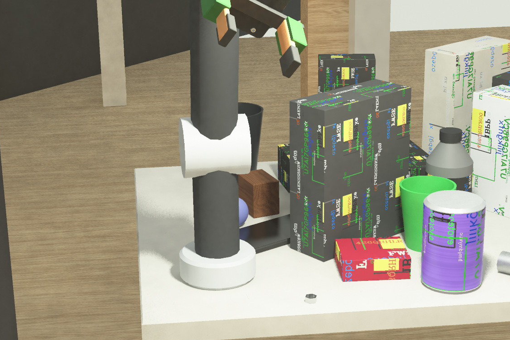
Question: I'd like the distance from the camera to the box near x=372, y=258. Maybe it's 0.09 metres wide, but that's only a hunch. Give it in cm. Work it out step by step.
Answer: Physical span ≈ 9.4 cm
Endpoints: (335, 260), (410, 257)
Span in pixels = √((410 - 335)² + (260 - 257)²) = 75 px
Focal length ≈ 1120 px
Depth = focal length · physical span / span in pixels = 1120 · 9.4 / 75 = 140.4 cm
